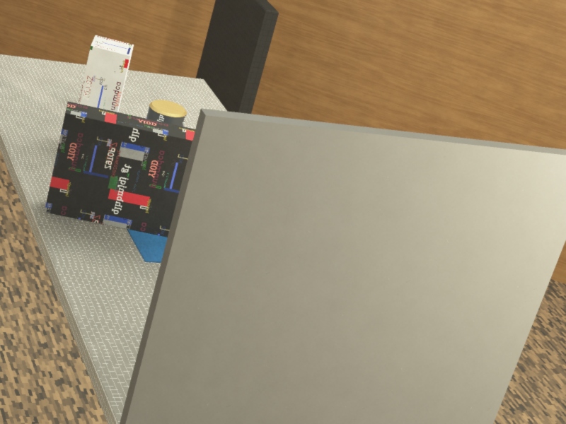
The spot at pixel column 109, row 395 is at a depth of 6.2 feet.
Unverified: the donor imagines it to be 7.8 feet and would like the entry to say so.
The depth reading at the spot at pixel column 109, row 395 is 6.2 feet.
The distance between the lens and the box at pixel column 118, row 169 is 7.5 feet.
